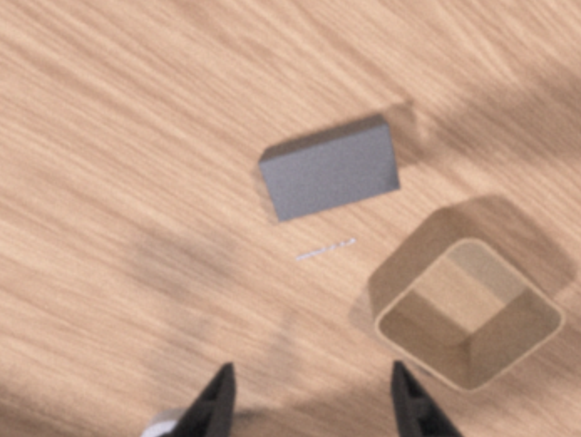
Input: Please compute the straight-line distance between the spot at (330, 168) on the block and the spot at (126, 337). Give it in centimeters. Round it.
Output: 25 centimeters.
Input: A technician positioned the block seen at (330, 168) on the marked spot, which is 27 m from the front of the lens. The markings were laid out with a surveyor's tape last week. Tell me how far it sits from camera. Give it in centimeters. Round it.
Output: About 27 centimeters, going by the photo. Is 27 m a typo?
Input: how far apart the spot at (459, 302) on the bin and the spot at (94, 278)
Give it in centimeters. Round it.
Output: 31 centimeters.
